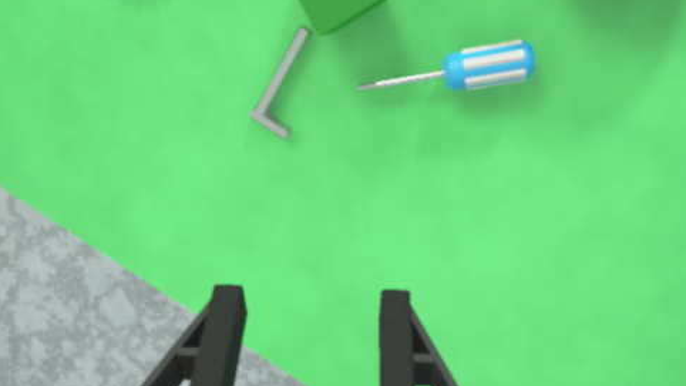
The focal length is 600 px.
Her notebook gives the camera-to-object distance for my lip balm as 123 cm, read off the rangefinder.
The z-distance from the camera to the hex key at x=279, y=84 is 33 cm.
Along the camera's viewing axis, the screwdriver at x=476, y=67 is 29.7 cm out.
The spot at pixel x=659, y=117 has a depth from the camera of 30.7 cm.
